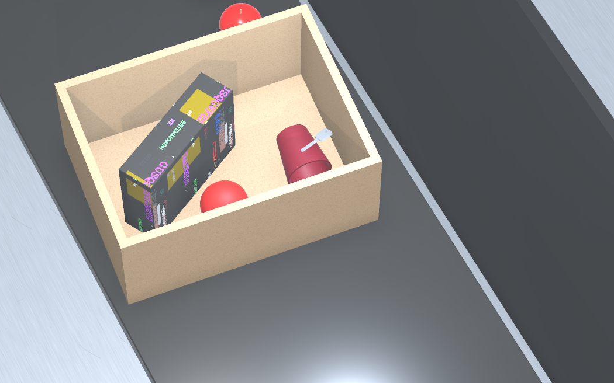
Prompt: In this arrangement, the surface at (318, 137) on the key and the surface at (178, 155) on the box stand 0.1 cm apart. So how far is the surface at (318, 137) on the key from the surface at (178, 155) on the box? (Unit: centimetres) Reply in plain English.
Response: I think there's been a mix-up: it looks like 24 cm, not 0.1 cm.

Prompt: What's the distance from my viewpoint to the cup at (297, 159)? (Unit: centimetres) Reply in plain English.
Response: I'd say 333 cm.

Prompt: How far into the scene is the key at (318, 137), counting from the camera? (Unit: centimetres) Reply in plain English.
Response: Depth: 334 cm.

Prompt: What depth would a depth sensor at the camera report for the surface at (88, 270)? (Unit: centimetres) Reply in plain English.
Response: Its depth is about 404 cm.

